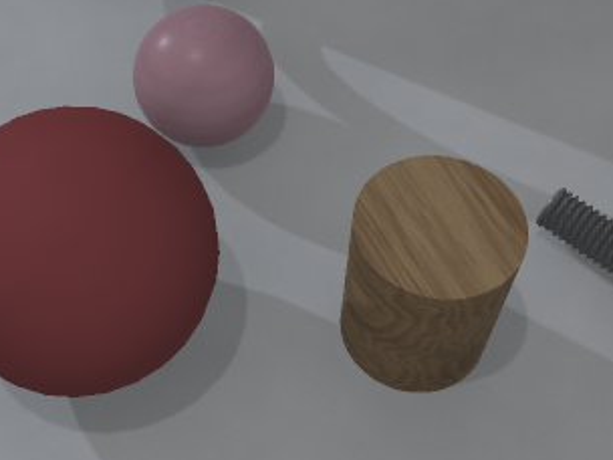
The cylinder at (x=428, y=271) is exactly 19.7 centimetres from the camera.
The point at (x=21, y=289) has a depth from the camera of 18 centimetres.
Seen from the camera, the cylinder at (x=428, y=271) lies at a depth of 19.7 centimetres.
